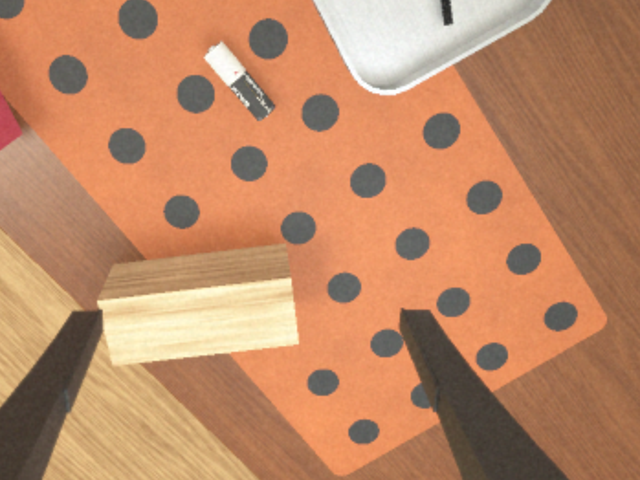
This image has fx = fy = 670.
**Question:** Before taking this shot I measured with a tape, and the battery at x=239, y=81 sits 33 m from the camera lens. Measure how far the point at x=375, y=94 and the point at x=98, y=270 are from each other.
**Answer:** 0.214 m

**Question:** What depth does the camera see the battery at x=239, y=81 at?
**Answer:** It looks closer to 0.386 m, so I'd double-check that 33 m.

